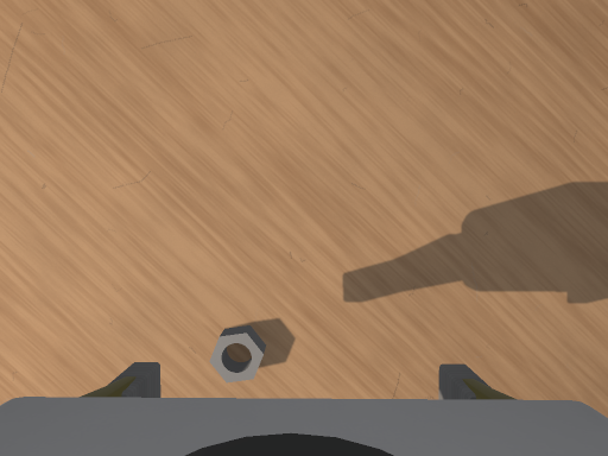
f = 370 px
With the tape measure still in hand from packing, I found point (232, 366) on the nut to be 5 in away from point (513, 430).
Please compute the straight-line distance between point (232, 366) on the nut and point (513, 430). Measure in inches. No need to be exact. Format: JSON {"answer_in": 5}
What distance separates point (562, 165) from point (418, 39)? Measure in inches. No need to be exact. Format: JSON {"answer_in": 3}
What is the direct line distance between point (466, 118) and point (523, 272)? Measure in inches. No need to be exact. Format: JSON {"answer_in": 3}
